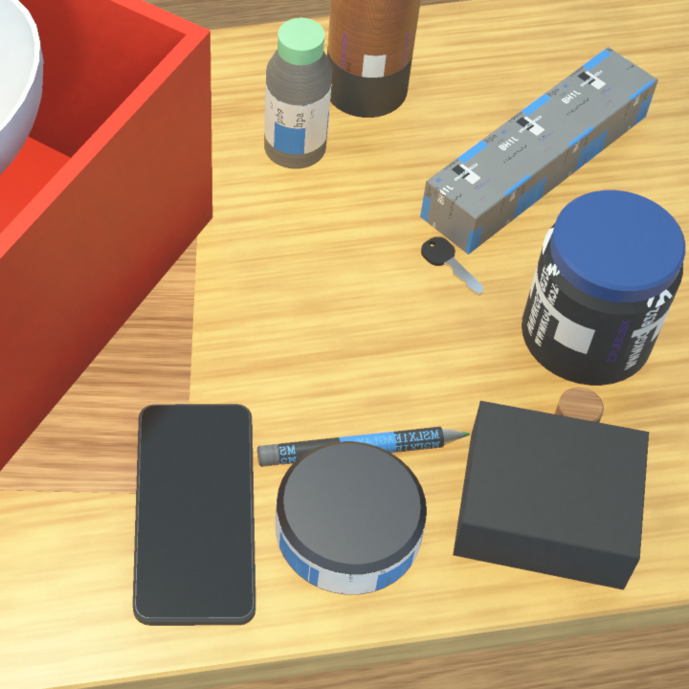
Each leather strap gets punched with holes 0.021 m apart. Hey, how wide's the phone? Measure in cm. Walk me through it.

Distance from the camera ≈ 84.8 cm
Endpoints: (135, 514), (254, 514)
Size in the image = 254 − 135 = 119 px
Focal length ≈ 1450 px
True size = distance from the camera × size in the image / focal length = 84.8 × 119 / 1450 = 7.0 cm
